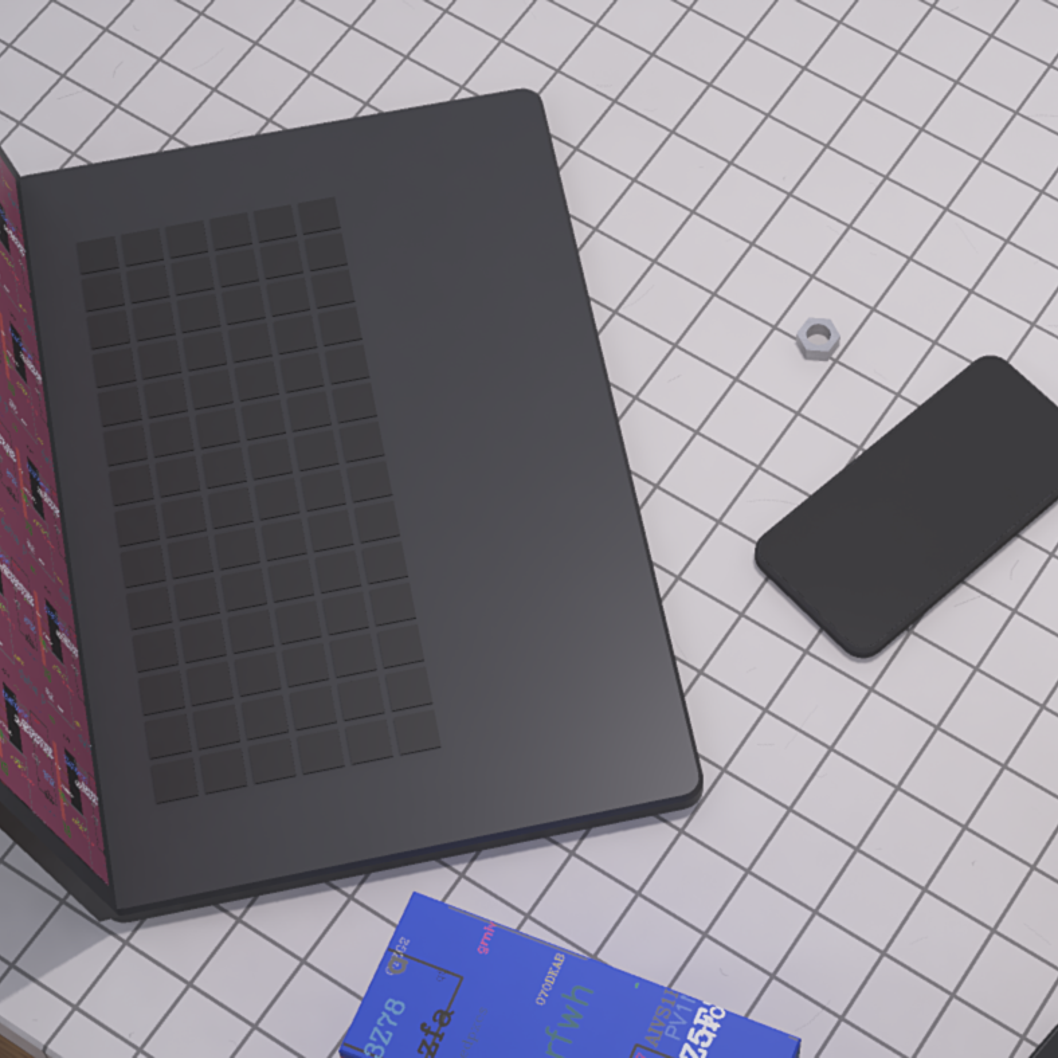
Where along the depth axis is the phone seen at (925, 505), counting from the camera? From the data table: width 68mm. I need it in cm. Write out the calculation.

True size ≈ 6.8 cm (as stated)
Opposite edges: (875, 443), (979, 565)
Size in the image = √((979 − 875)² + (565 − 443)²) = 160 px
Focal length ≈ 2890 px
Distance = focal length × true size / size in the image = 2890 × 6.8 / 160 = 122.8 cm
